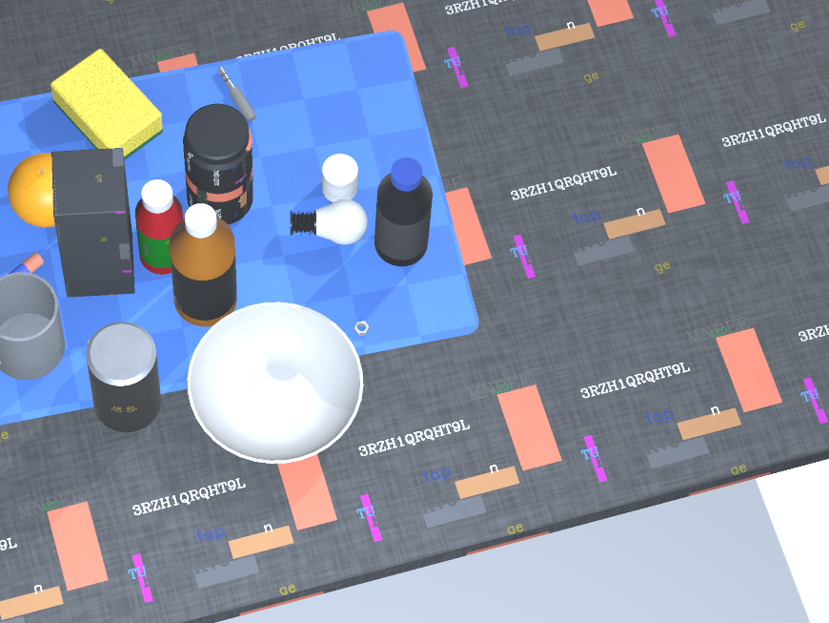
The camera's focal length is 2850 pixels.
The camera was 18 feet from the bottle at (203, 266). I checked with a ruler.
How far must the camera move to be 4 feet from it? 14 feet.
